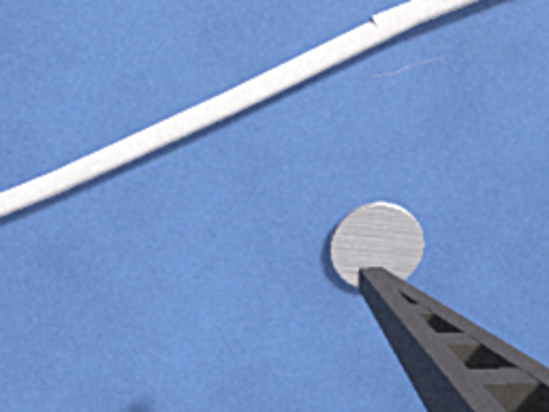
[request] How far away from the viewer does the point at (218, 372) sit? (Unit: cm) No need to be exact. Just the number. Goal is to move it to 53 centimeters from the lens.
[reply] 18
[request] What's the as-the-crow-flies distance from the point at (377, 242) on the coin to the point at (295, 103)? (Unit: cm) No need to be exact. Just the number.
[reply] 4
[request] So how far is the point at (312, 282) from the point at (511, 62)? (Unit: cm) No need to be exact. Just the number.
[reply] 7
